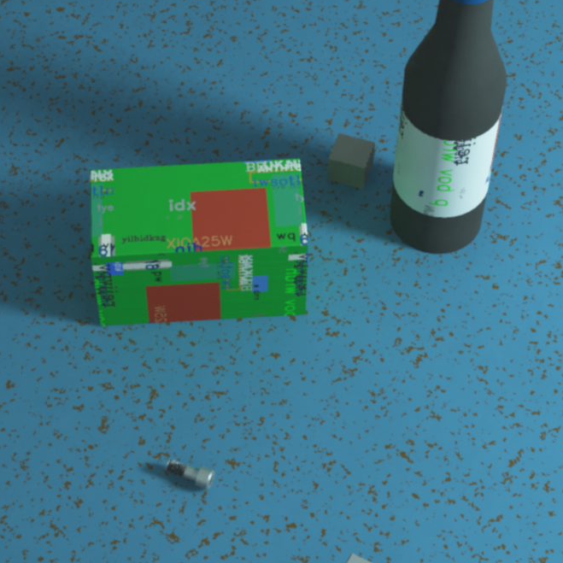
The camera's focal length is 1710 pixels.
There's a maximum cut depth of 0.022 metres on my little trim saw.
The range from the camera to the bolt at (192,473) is 1 metre.
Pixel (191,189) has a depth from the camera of 1.03 metres.
